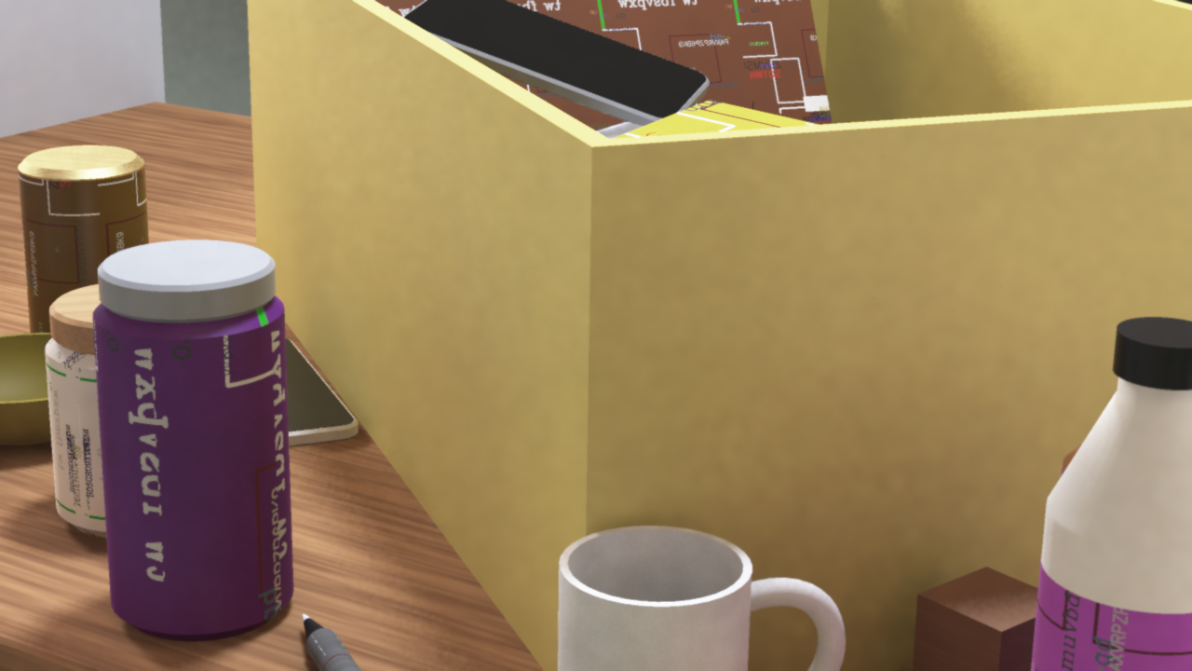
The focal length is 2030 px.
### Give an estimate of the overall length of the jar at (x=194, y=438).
The longest visible dimension of the jar at (x=194, y=438) is 16.1 cm.

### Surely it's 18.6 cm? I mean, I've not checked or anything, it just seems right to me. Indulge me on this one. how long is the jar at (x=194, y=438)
The longest visible dimension of the jar at (x=194, y=438) is 16.1 cm.

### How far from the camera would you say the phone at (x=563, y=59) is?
The camera sees the phone at (x=563, y=59) at a depth of 105.8 cm.

